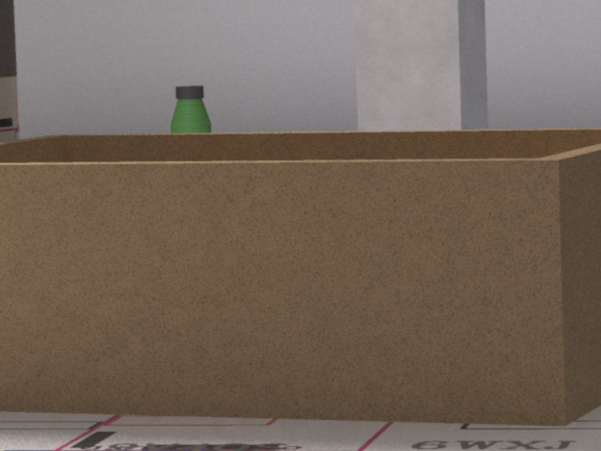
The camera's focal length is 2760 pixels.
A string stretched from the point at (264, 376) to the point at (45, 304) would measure 0.12 m.
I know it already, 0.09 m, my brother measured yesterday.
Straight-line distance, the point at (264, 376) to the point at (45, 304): 0.09 m.
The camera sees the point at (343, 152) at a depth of 1.18 m.
